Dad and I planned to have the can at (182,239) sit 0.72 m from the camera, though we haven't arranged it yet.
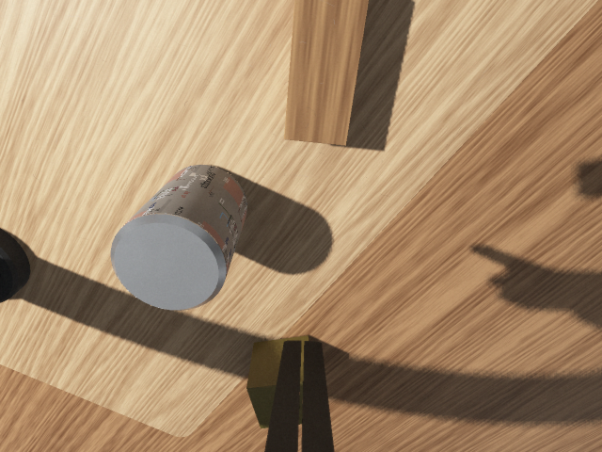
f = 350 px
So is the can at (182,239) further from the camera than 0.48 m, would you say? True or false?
False.
